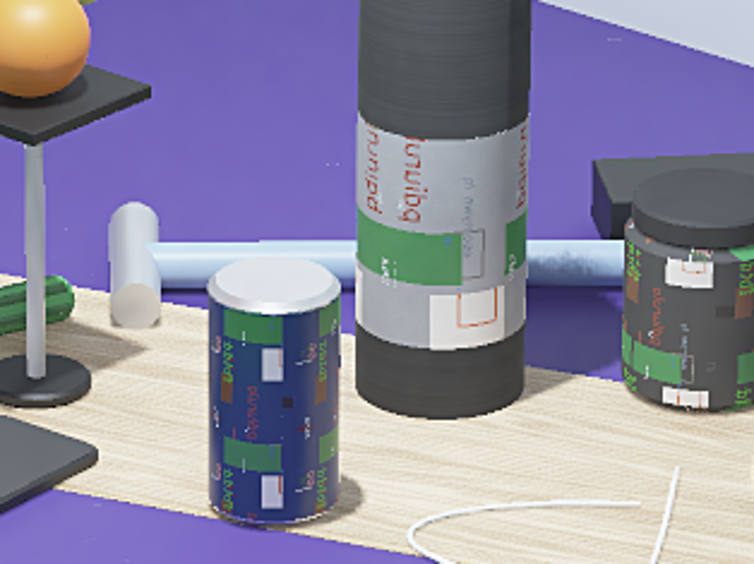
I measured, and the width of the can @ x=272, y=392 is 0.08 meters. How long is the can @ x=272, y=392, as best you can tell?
0.16 meters.
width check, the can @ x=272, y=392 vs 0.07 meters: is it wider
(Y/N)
Y.
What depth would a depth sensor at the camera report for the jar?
The camera is 4.52 meters from the jar.
